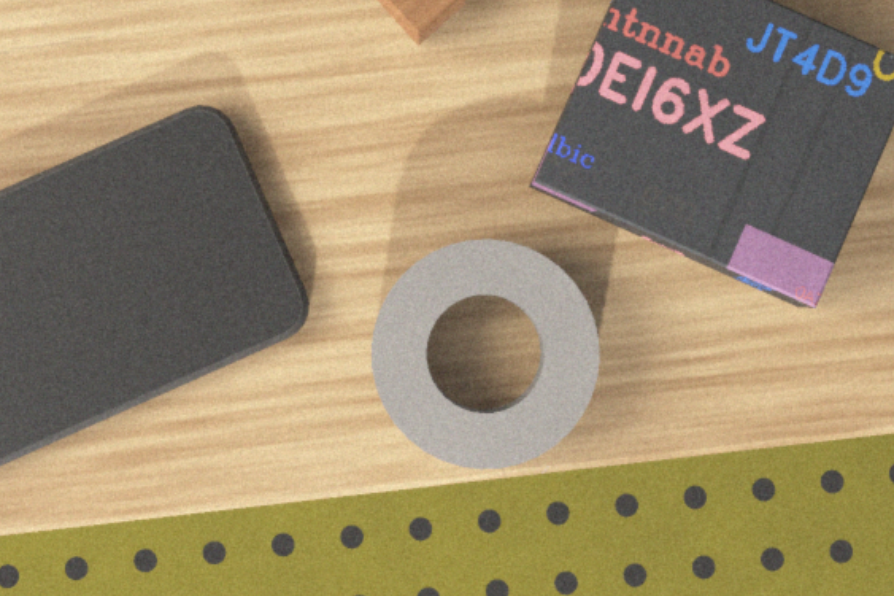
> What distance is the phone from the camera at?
about 587 mm
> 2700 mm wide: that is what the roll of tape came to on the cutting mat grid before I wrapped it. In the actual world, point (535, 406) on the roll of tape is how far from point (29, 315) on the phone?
about 142 mm
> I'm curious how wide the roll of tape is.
It looks closer to 61 mm, so I'd double-check that 2700 mm.
